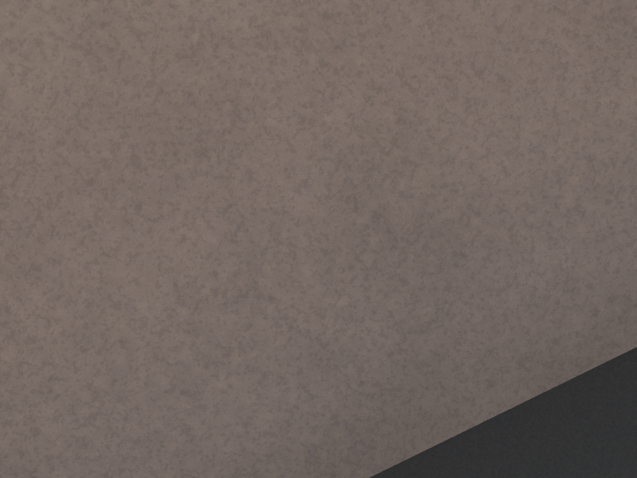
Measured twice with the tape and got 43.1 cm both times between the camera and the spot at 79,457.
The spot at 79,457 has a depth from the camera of 43.1 cm.
